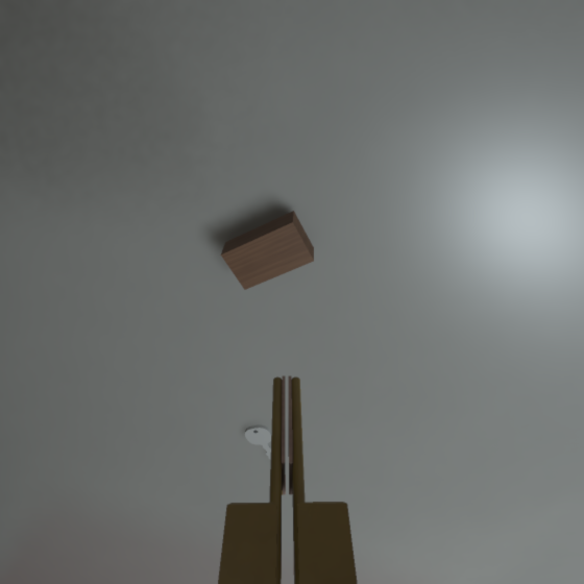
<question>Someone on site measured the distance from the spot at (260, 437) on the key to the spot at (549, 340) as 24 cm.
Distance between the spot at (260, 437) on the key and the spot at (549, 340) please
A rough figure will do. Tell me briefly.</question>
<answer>I get 24 cm.</answer>
